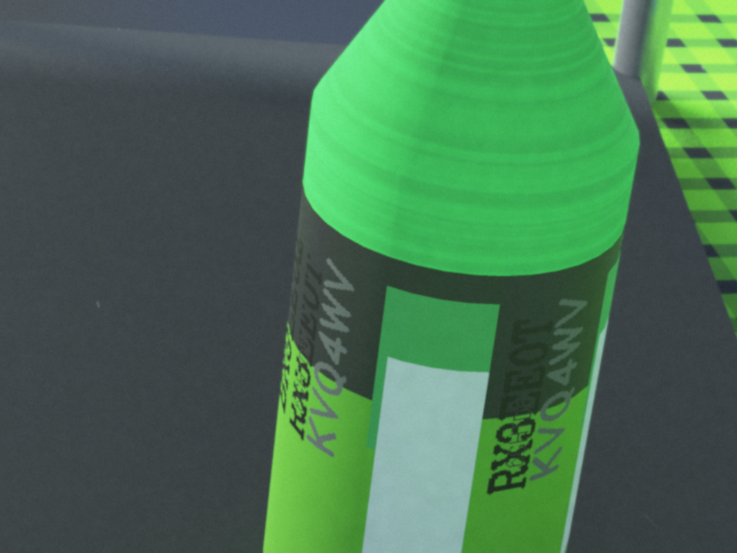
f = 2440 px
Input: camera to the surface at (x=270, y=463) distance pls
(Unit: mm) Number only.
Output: 602
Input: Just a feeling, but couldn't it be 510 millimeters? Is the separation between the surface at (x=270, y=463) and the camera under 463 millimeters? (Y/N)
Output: N.
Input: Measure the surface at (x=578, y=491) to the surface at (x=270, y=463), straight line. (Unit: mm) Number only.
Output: 77
